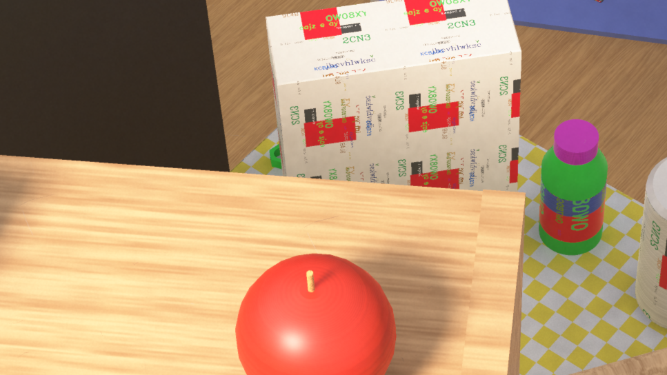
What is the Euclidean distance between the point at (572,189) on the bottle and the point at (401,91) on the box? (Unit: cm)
16.3
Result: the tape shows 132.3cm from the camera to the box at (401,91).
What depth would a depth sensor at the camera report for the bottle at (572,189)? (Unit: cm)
141.4
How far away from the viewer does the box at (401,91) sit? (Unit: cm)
132.3
